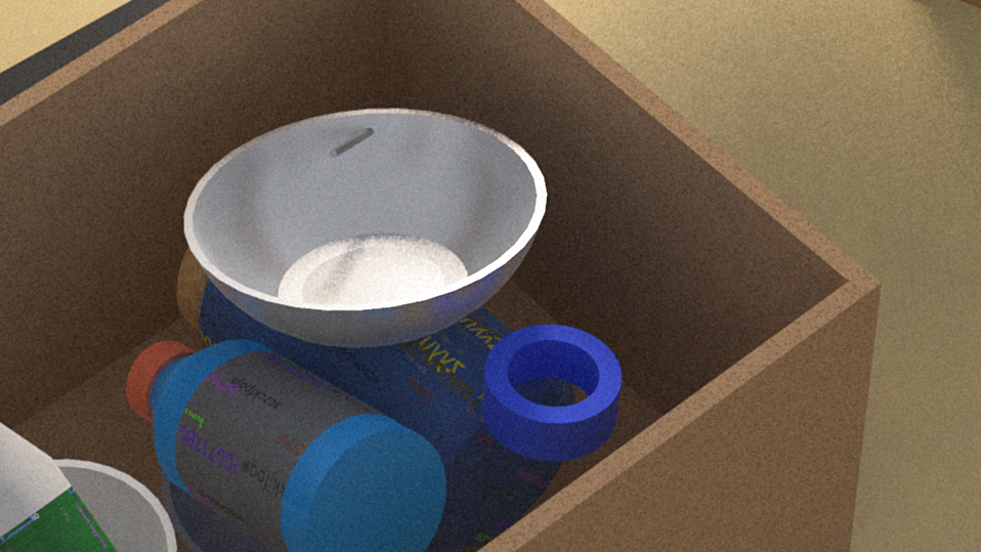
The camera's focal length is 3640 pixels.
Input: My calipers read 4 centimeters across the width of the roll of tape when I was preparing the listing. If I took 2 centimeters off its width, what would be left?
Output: 2 centimeters
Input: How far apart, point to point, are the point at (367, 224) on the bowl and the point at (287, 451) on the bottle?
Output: Around 11 centimeters
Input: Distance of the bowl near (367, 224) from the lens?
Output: Around 115 centimeters
